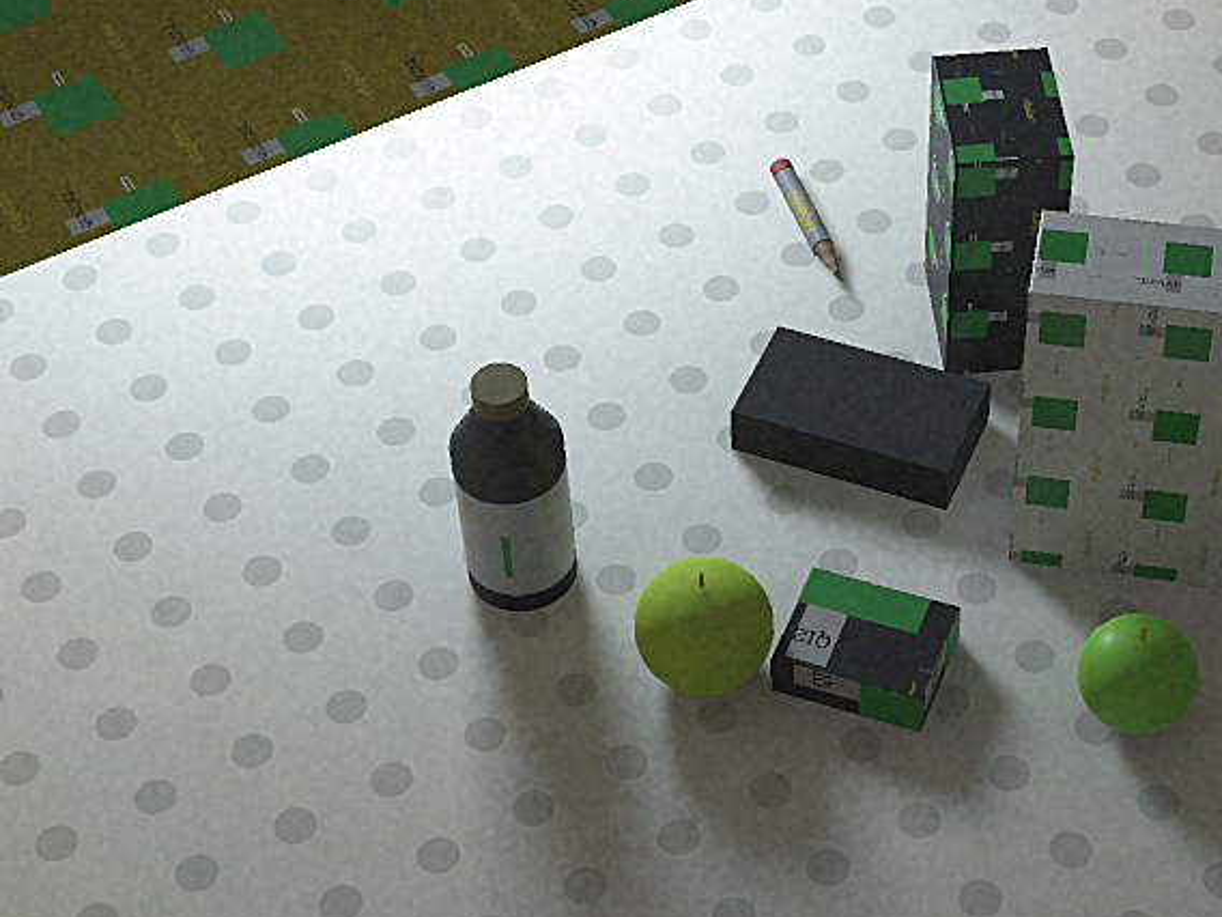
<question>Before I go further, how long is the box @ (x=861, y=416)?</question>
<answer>0.14 m</answer>
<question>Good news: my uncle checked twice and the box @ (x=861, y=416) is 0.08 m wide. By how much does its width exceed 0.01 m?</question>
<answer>0.07 m</answer>
